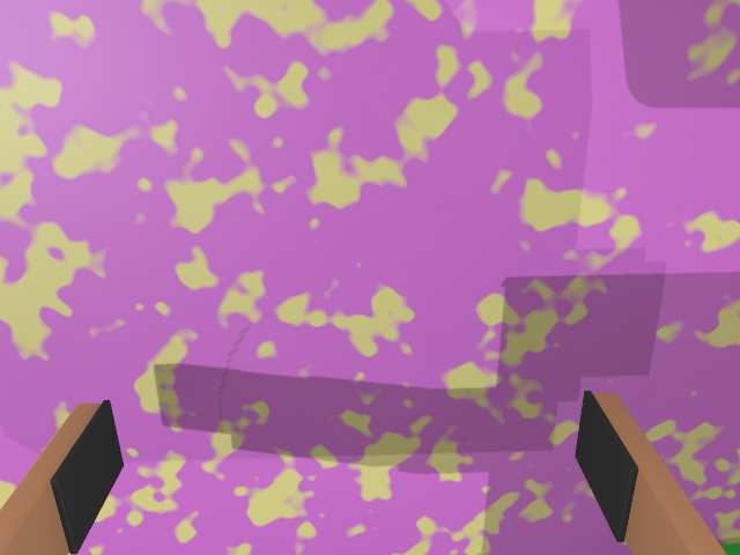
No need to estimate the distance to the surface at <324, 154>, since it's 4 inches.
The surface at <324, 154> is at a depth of 4 inches.
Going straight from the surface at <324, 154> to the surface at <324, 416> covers 2 inches.
